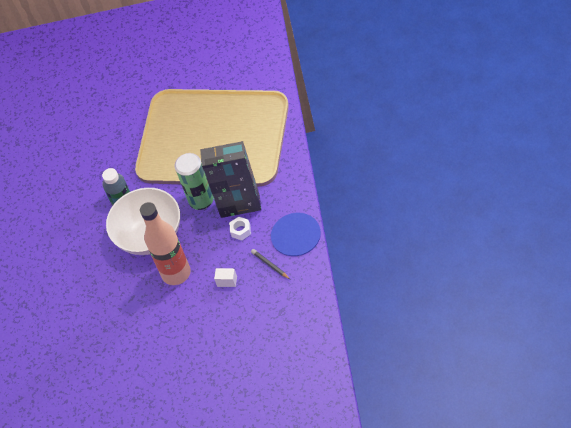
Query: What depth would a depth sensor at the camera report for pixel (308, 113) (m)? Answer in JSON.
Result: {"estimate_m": 3.41}
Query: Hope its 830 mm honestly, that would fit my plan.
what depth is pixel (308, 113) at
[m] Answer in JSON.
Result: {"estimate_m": 3.41}
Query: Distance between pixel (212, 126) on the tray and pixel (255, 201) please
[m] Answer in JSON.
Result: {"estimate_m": 0.25}
